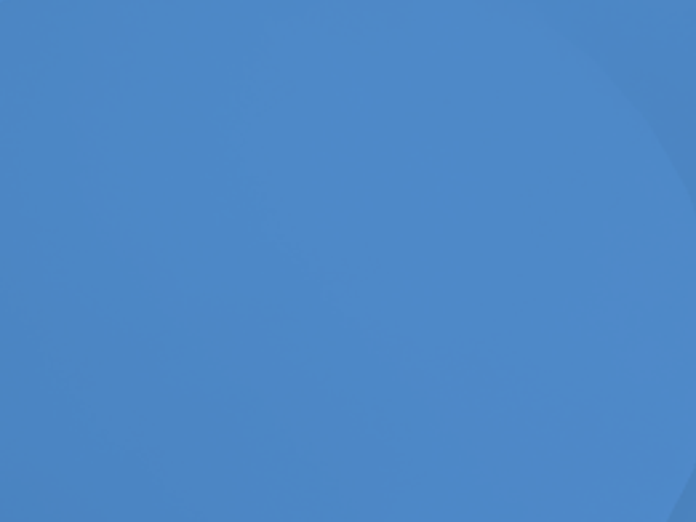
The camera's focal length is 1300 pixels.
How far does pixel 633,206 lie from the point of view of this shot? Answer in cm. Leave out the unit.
17.7
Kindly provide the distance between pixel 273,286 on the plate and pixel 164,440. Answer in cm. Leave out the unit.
3
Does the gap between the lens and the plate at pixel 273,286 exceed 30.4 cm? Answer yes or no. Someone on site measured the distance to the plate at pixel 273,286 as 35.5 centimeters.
yes
